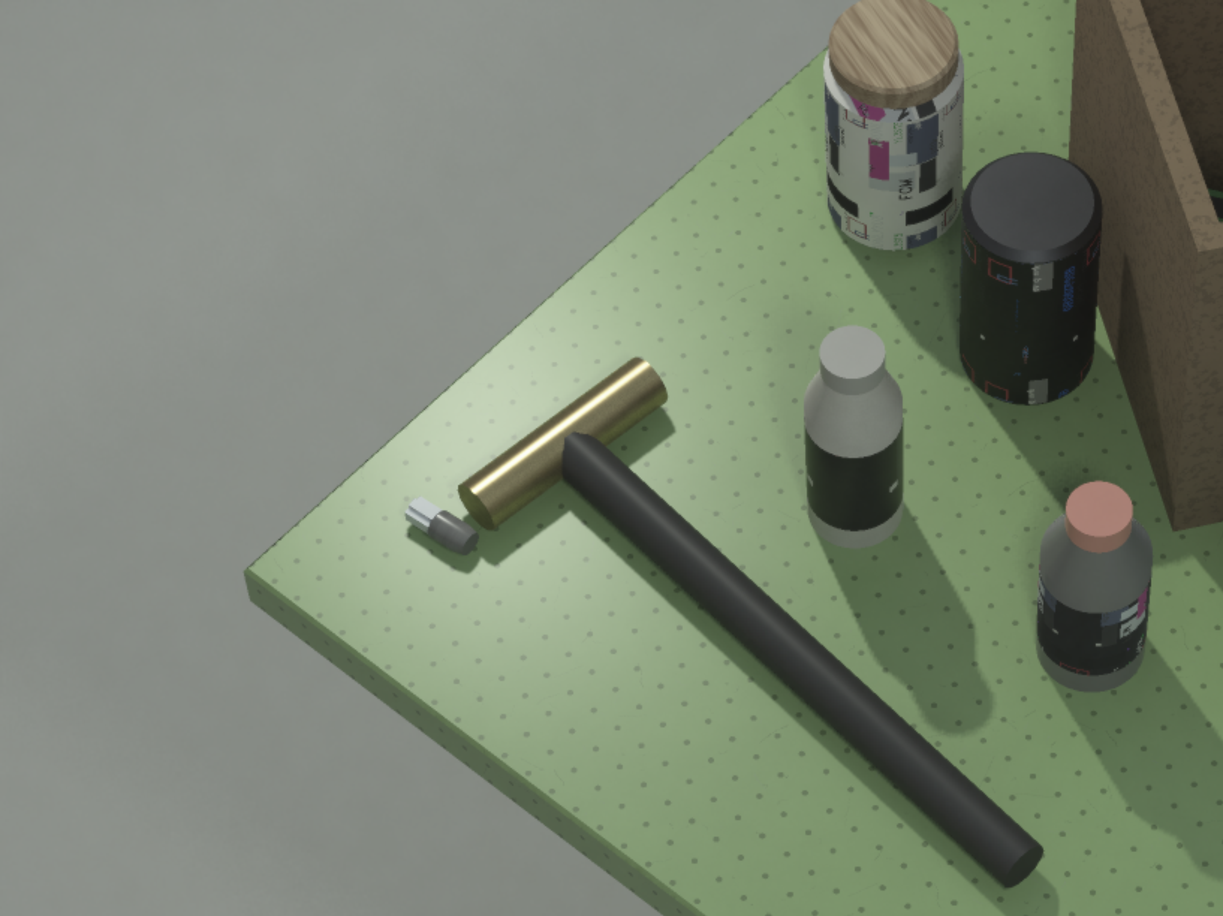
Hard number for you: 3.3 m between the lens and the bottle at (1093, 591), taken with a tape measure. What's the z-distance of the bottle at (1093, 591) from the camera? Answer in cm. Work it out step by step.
Distance from the camera ≈ 330.0 cm (given)
There's nothing to calculate: the depth is 330.0 cm.
